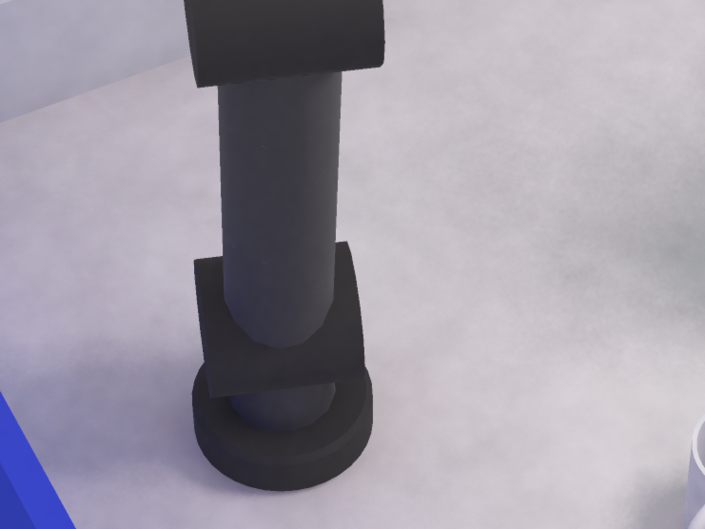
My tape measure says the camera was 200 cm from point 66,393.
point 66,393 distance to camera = 200 cm
